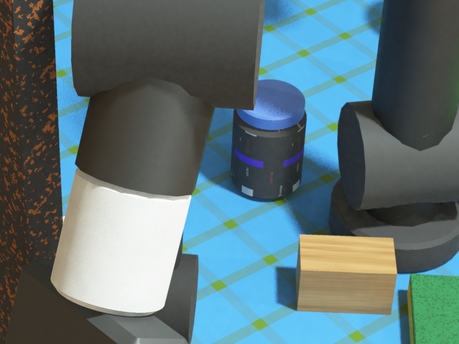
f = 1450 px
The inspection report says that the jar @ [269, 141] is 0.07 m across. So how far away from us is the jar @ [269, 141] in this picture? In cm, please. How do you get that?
Real size = 7.0 cm (your figure)
Endpoints: (232, 137), (304, 141)
Size in the image = sqrt((304 - 232)^2 + (141 - 137)^2) = 72 px
Distance from the camera = focal length * real size / size in the image = 1450 * 7.0 / 72 = 141.0 cm
